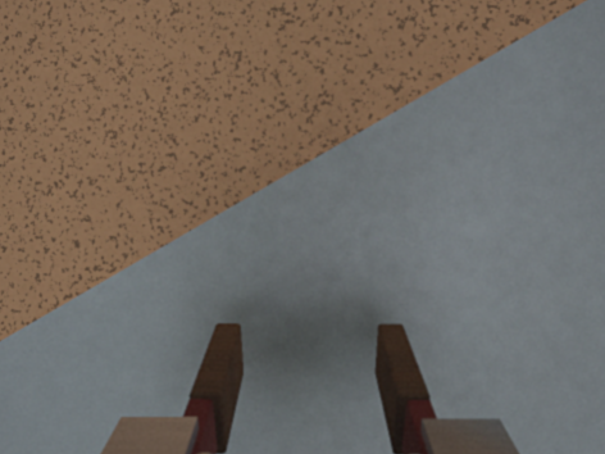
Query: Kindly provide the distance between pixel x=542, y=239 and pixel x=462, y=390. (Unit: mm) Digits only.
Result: 55
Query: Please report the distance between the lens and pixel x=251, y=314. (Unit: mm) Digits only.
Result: 148
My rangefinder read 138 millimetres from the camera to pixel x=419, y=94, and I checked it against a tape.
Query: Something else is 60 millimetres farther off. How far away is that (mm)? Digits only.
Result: 198
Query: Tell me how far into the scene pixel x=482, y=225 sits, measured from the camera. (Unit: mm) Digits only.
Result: 135
